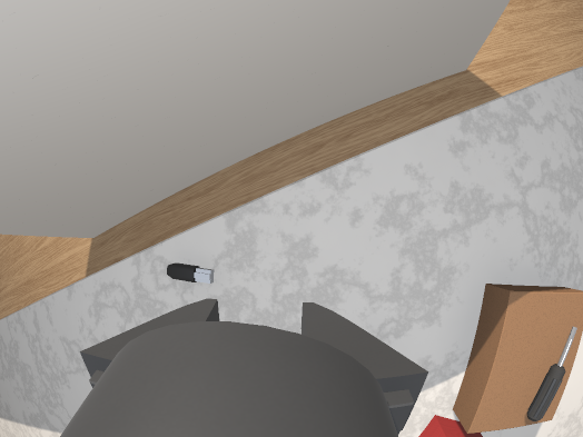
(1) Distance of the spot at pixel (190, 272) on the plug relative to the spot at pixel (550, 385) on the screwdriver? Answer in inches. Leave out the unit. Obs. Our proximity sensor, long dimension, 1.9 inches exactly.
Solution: 12.6
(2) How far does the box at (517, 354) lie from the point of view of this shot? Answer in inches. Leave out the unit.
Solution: 6.3
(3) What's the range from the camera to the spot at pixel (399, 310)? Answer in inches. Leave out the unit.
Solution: 8.7
